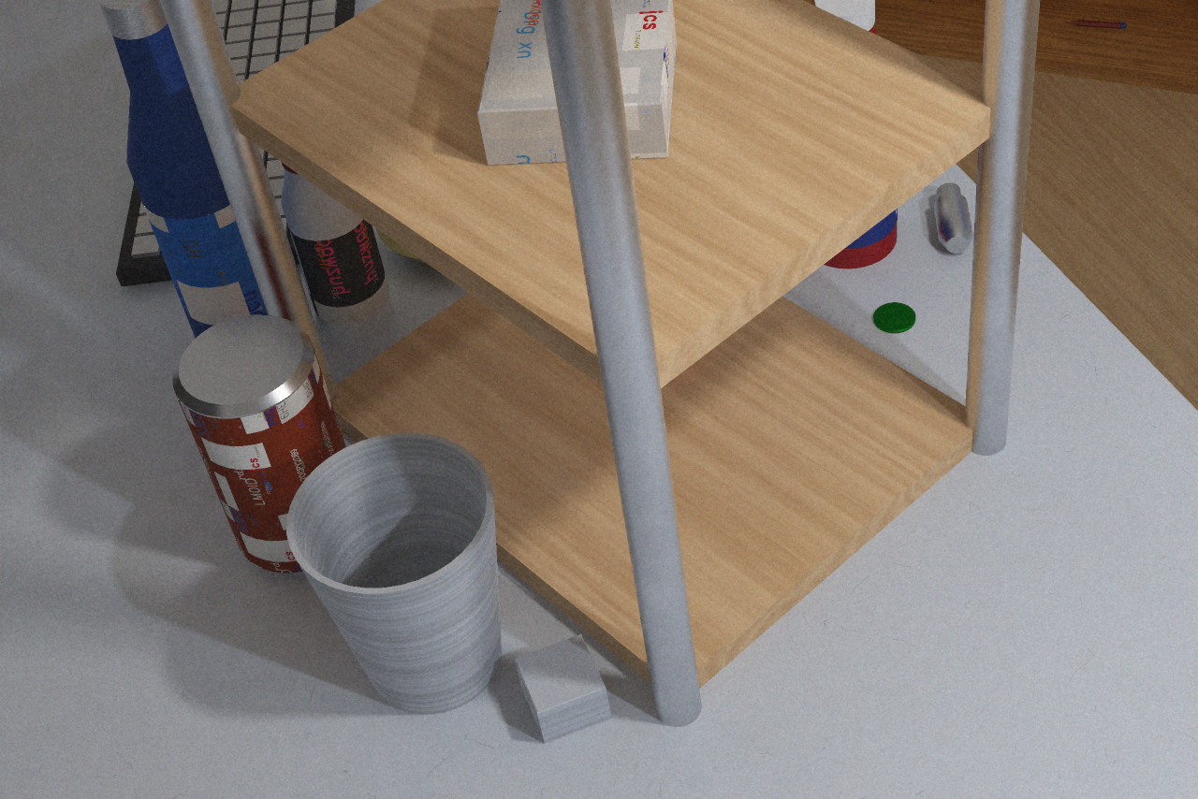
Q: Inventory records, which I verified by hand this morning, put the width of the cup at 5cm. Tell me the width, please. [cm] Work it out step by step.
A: Real span ≈ 5.0 cm (as stated)
There's nothing to calculate: the width is 5.0 cm.
